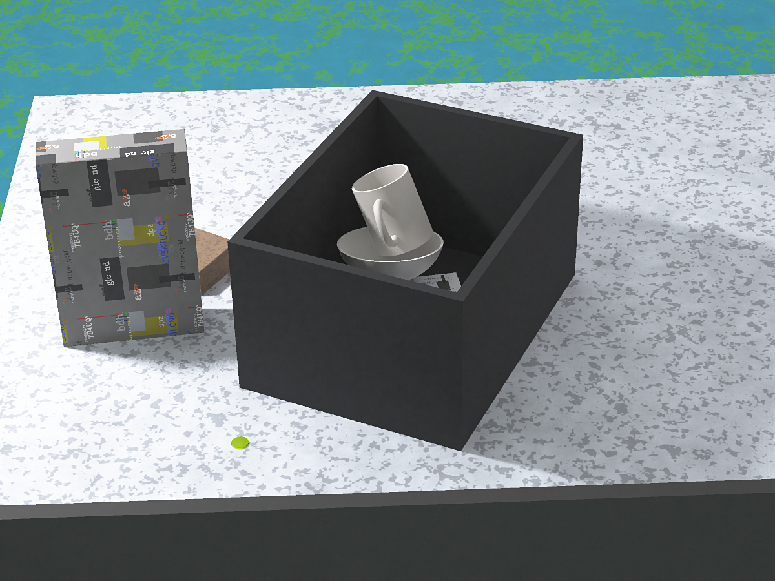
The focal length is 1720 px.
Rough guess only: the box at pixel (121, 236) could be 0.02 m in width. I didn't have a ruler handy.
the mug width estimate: 0.07 m.
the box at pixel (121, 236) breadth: 0.18 m.
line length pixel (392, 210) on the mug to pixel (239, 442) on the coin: 0.35 m.
